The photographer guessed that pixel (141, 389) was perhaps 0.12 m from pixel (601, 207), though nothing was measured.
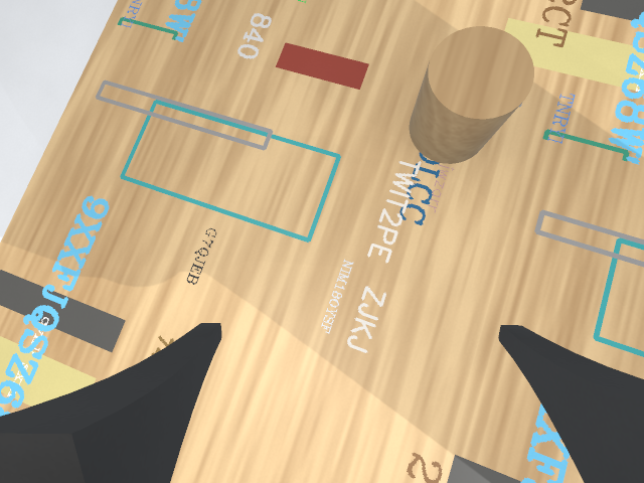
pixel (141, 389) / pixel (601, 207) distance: 0.149 m
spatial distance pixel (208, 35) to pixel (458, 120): 0.115 m
